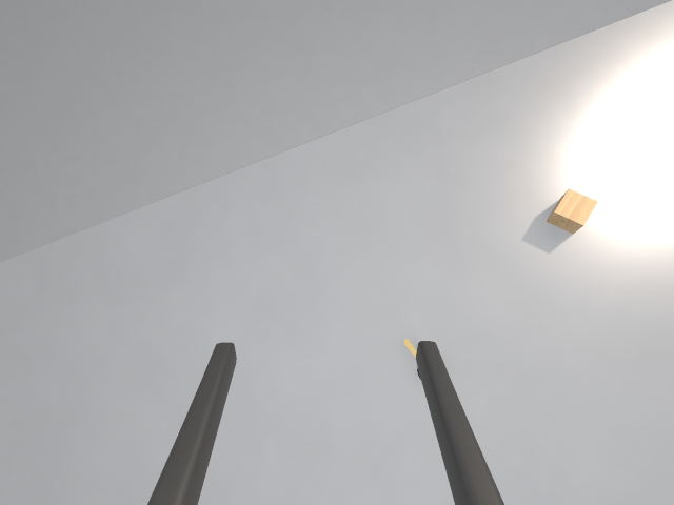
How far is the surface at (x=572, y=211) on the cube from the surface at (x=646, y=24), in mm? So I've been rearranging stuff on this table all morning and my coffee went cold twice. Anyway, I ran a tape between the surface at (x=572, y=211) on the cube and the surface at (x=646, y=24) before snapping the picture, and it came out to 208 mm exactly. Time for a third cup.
208 mm
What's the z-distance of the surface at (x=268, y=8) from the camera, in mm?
1358 mm
